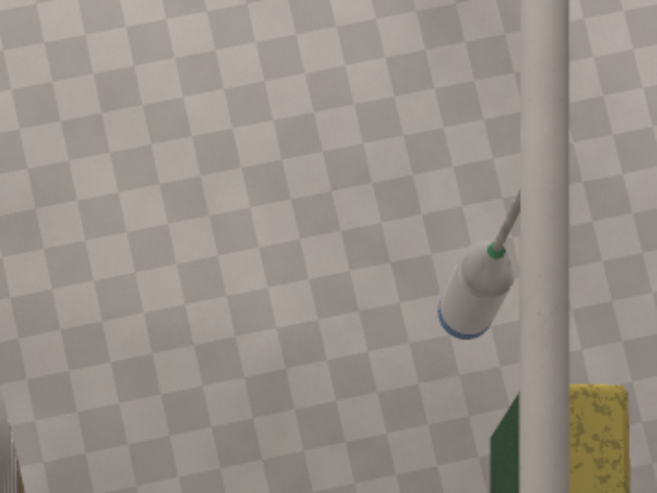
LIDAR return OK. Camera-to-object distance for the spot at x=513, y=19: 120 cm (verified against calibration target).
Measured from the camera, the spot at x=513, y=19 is 120 cm away.
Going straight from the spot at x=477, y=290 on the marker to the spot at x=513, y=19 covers 21 cm.
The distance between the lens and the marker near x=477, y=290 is 102 cm.
